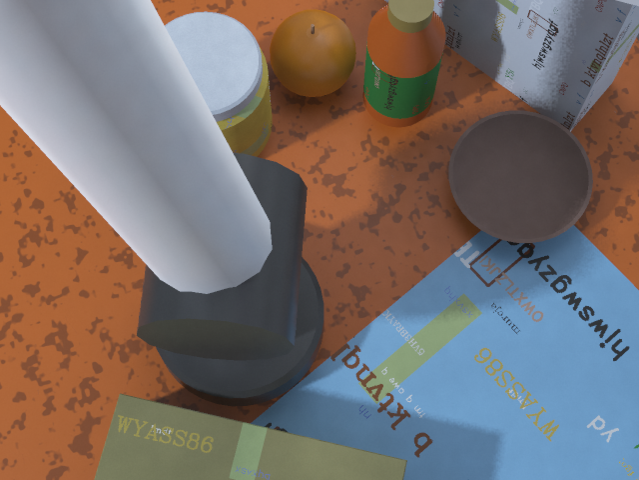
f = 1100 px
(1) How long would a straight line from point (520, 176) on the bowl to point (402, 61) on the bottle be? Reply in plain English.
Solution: A straight line from point (520, 176) on the bowl to point (402, 61) on the bottle would be 139 millimeters long.
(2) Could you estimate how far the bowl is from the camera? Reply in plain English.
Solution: The bowl sits 816 millimeters from the camera.
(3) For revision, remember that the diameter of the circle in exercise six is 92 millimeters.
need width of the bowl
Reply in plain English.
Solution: In reality, the bowl is 103 millimeters wide.
